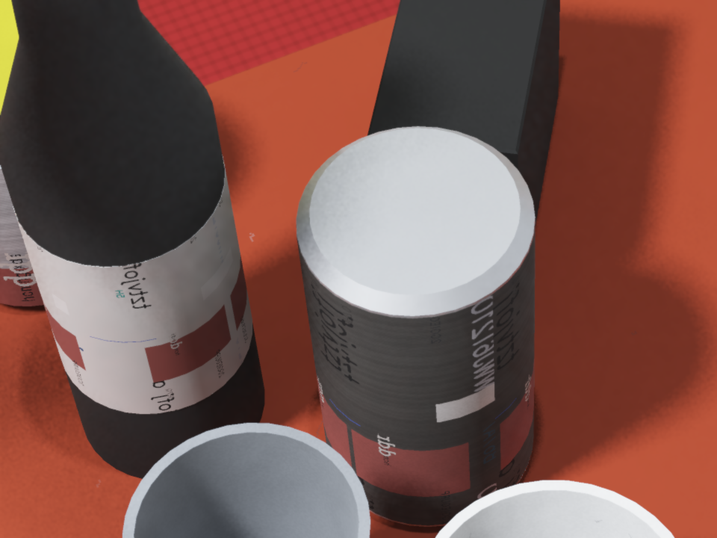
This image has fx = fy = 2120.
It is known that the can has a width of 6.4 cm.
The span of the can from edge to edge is 6.4 cm.
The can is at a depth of 56.5 cm.
